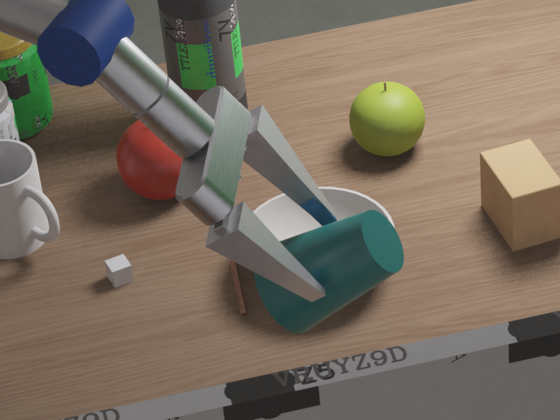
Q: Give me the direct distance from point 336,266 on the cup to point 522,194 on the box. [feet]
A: About 0.9 feet
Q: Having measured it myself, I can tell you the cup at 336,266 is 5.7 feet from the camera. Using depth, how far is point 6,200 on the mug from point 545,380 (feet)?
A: About 2.5 feet
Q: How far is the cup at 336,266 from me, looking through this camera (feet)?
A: 5.7 feet
